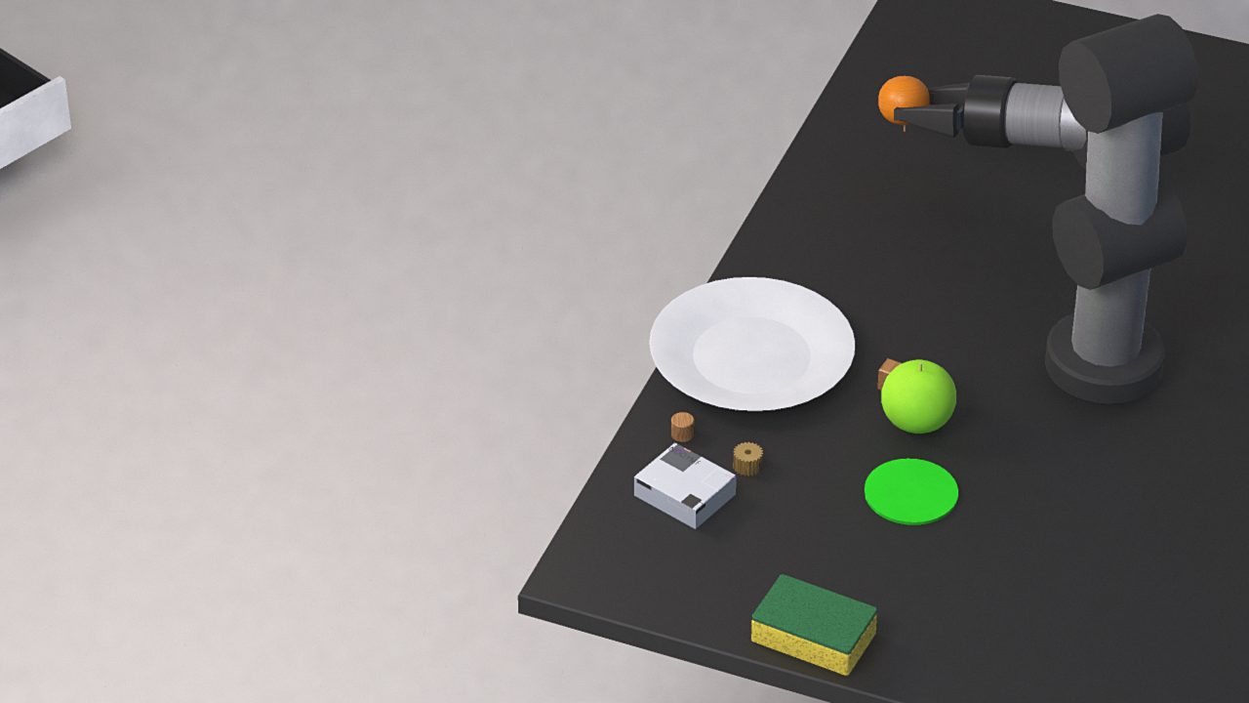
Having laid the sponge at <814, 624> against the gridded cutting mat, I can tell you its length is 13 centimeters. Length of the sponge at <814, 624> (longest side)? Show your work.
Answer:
Real span = 13.0 cm, as given
Answer: 13.0 cm
